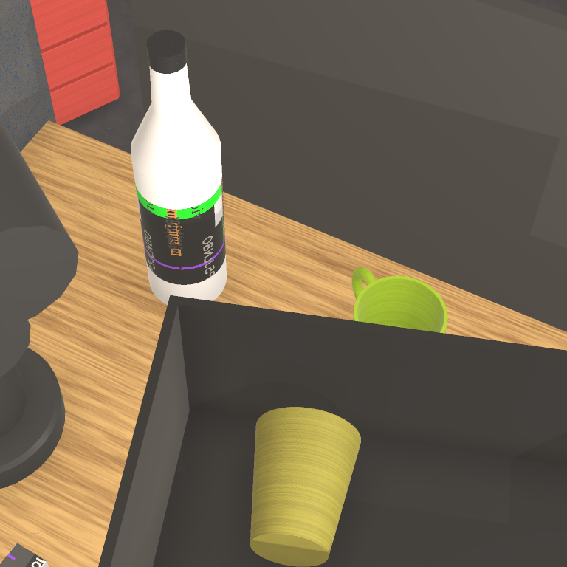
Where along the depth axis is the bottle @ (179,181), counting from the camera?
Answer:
The bottle @ (179,181) has a depth from the camera of 914 mm.
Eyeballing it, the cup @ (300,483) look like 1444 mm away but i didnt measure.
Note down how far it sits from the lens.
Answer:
The distance between the lens and the cup @ (300,483) is 868 mm.
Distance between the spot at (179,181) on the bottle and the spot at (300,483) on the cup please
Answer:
Measured point to point, the spot at (179,181) on the bottle and the spot at (300,483) on the cup are 264 mm apart.
